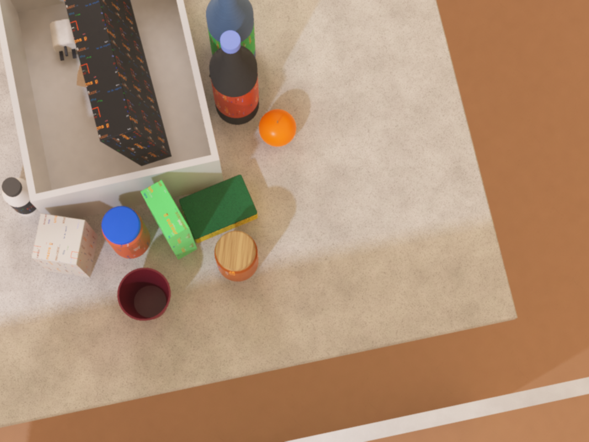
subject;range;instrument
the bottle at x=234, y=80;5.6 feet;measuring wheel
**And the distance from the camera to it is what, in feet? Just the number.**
5.6

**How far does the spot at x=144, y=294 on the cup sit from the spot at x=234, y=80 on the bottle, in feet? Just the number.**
1.3

